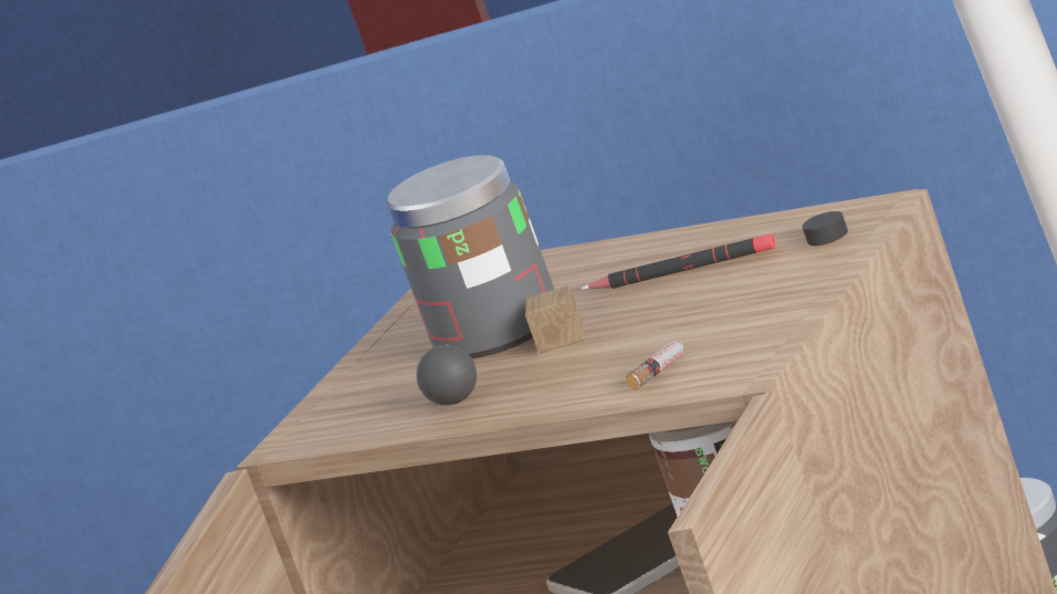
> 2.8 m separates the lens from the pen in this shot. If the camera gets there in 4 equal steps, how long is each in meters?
0.7 m
